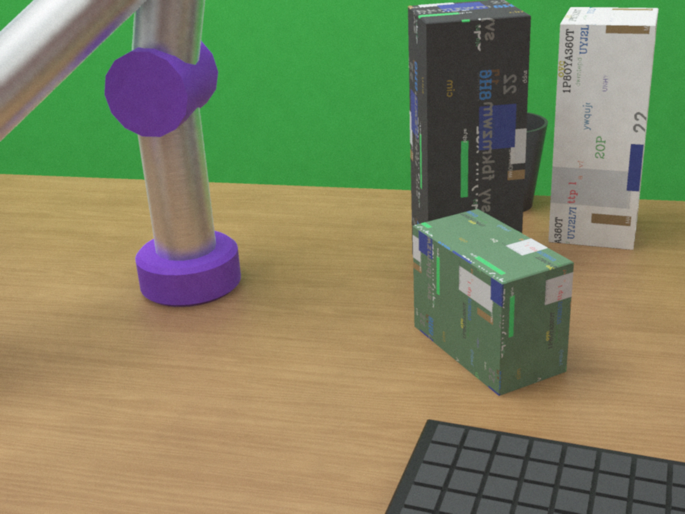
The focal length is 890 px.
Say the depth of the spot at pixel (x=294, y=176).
Approx. 128.7 centimetres.
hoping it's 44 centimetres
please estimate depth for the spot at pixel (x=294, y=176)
Approx. 128.7 centimetres.
